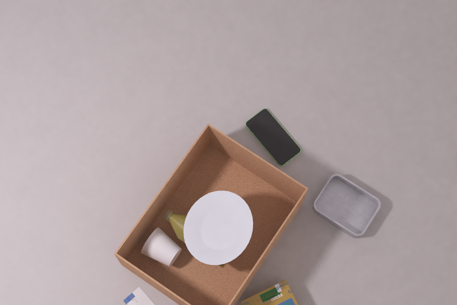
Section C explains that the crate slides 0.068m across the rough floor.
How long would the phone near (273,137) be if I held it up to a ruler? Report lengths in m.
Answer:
0.16 metres.
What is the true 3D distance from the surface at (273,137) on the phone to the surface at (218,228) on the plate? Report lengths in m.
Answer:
0.33 metres
